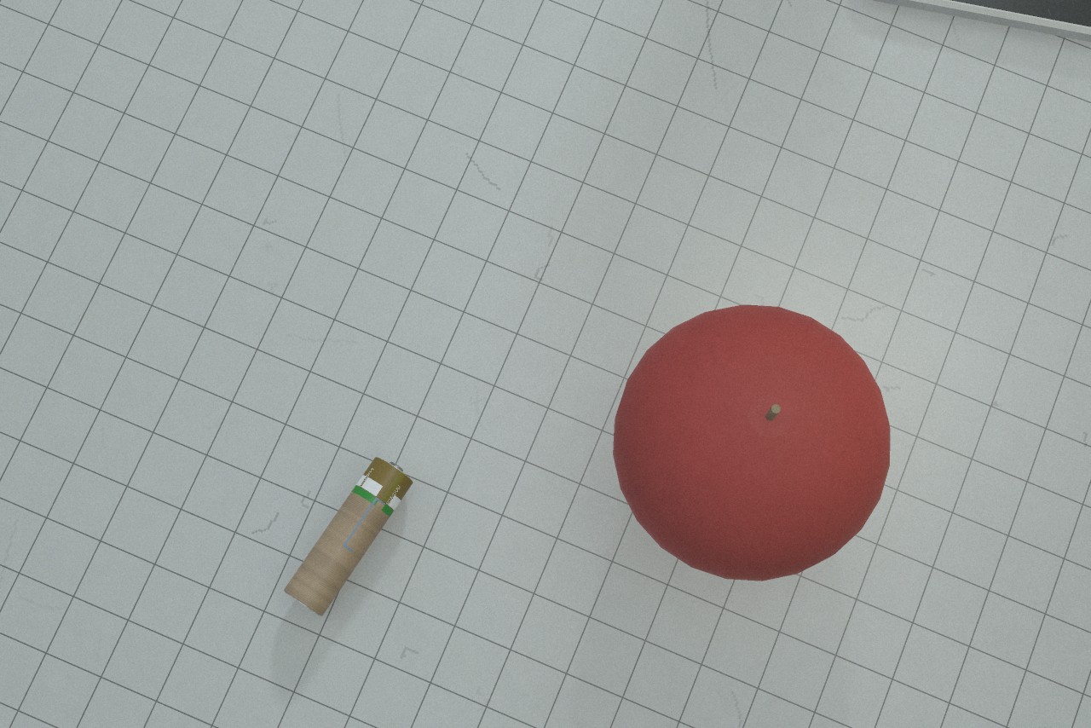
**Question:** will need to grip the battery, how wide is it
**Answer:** 1.4 cm

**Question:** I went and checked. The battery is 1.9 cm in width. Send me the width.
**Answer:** 1.9 cm

